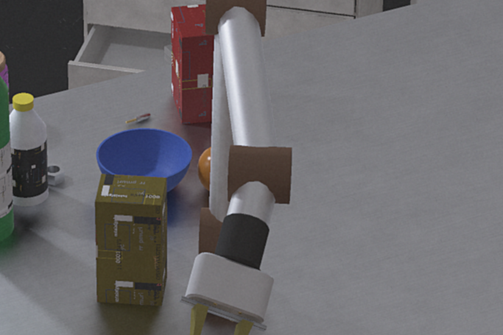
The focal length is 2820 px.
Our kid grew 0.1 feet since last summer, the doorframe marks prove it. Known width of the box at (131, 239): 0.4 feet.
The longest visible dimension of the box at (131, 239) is 0.8 feet.
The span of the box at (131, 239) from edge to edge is 0.4 feet.
